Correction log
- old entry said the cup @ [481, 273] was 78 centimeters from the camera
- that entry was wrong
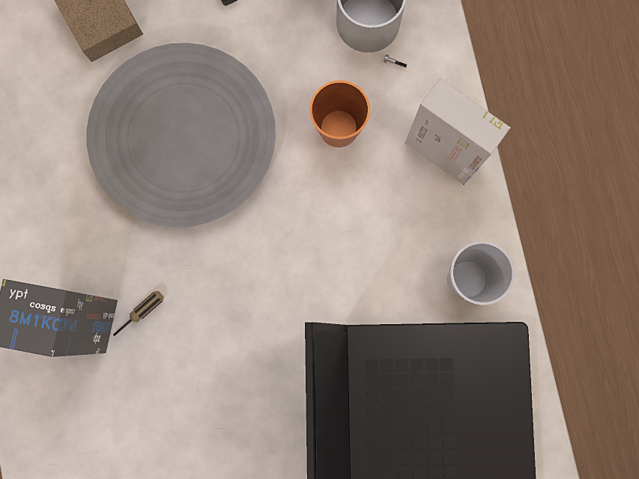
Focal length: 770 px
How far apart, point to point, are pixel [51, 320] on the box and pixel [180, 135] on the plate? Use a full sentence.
A straight line from pixel [51, 320] on the box to pixel [180, 135] on the plate would be 33.1 centimeters long.
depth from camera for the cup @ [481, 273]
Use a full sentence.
The range from the camera to the cup @ [481, 273] is 100.2 centimeters.
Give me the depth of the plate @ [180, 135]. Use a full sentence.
The camera sees the plate @ [180, 135] at a depth of 103 centimeters.
